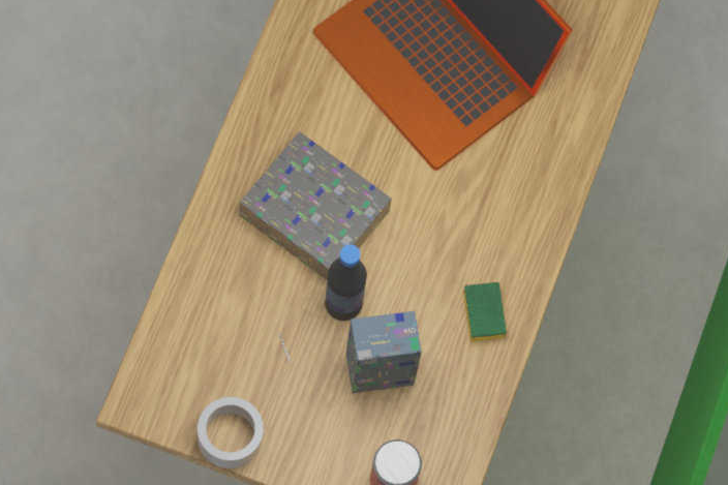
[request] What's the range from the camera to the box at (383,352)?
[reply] 4.23 m
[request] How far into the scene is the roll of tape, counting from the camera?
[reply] 4.33 m
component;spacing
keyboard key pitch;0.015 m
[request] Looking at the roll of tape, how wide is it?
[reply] 0.1 m
